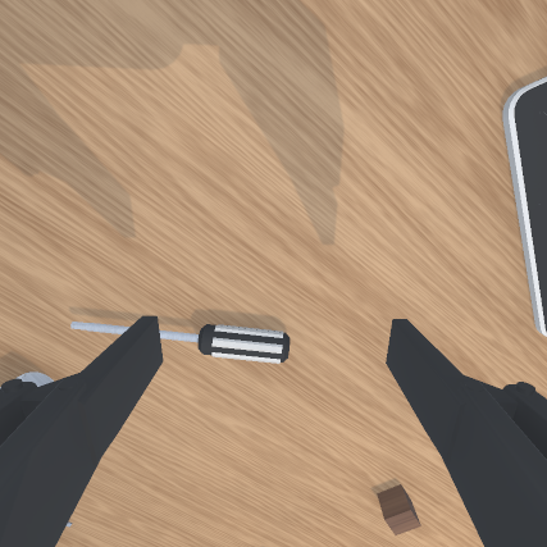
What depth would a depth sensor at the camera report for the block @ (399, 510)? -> Somewhere near 24.4 centimeters.
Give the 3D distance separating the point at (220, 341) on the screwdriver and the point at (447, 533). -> I'd say 29.4 centimeters.
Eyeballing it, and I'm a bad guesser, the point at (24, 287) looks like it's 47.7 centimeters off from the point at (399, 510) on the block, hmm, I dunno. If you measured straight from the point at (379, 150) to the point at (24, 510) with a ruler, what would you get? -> Somewhere around 20.4 centimeters.
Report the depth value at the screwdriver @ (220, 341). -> It's 20.4 centimeters away.
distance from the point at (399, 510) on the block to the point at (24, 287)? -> About 32.5 centimeters apart.
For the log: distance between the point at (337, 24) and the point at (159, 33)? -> 9 centimeters or so.
